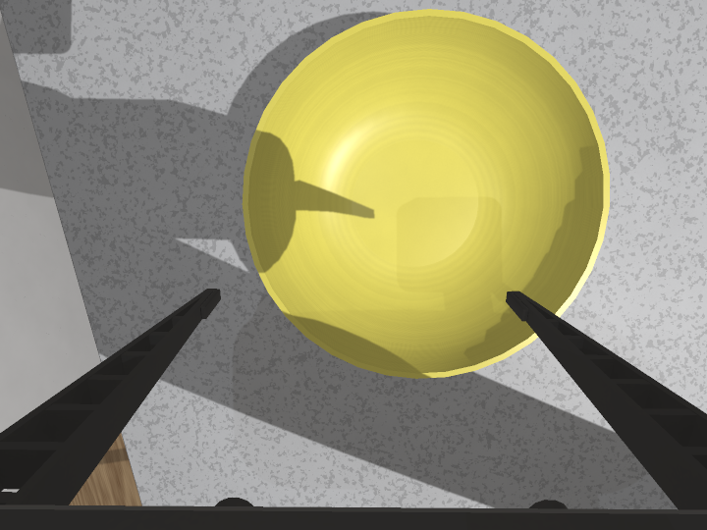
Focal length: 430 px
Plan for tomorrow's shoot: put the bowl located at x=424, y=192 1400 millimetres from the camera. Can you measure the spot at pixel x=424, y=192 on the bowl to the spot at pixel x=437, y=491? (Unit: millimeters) 198 millimetres
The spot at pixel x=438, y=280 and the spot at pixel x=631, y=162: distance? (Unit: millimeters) 130 millimetres
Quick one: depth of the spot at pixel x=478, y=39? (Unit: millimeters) 208 millimetres
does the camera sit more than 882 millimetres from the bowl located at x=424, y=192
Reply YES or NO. NO
